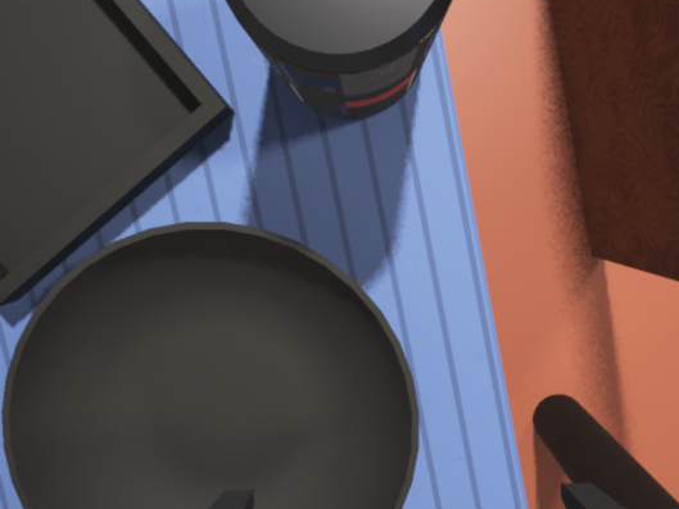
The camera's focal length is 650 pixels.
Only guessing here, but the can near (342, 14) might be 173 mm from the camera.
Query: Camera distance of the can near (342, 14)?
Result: around 165 mm
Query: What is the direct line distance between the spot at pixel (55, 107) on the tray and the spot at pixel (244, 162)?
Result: around 86 mm
